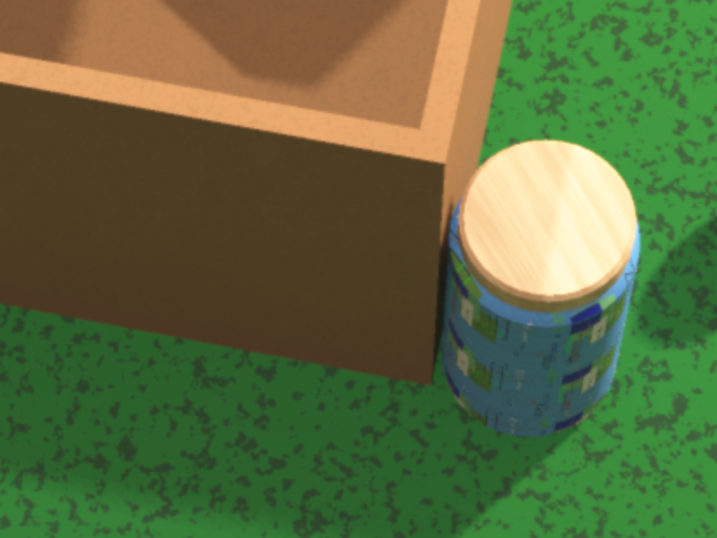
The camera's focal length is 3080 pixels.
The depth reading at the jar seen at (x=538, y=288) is 119.5 centimeters.
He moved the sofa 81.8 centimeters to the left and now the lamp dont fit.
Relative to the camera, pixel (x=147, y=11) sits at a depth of 140.8 centimeters.
